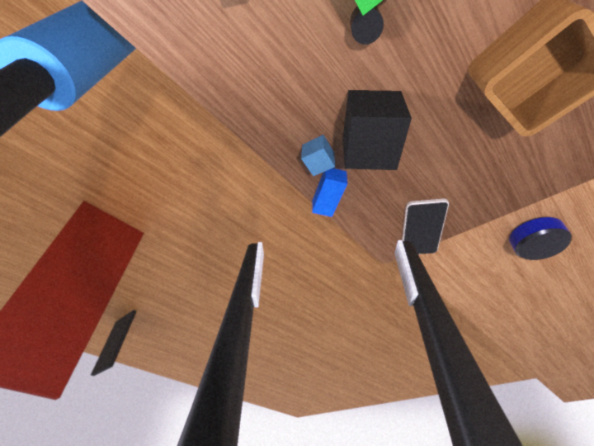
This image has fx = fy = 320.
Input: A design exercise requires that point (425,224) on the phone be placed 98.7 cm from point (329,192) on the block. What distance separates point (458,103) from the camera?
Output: 40.8 cm
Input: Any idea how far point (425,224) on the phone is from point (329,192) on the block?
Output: 19.7 cm
